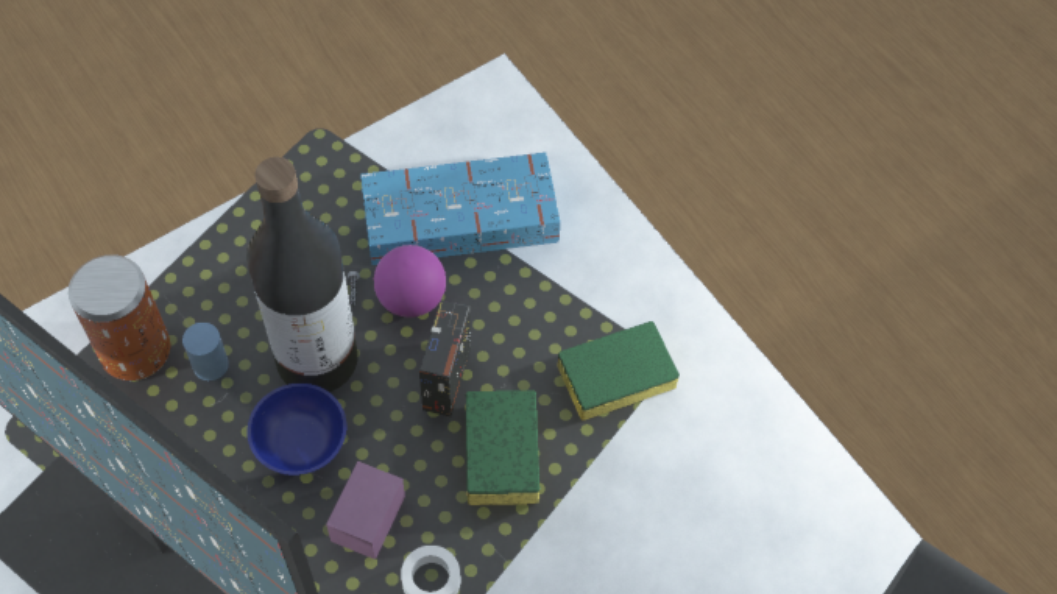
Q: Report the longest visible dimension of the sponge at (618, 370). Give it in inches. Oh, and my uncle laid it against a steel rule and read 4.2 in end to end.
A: 4.2
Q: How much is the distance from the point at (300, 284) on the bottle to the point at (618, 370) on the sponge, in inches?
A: 13.6
